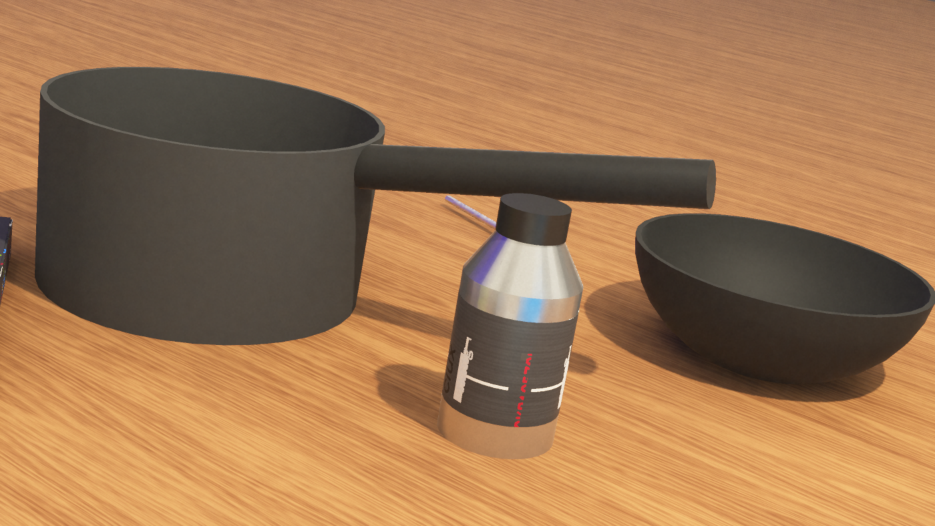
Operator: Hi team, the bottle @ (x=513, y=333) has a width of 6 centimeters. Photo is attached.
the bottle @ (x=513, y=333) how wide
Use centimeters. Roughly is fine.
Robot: The width of the bottle @ (x=513, y=333) is 6 centimeters.
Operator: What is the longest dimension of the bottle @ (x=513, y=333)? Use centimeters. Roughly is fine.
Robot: The span of the bottle @ (x=513, y=333) along its longest direction is 13 centimeters.
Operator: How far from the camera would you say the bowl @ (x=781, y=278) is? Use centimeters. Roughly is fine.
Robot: The camera is separated from the bowl @ (x=781, y=278) by 94 centimeters.
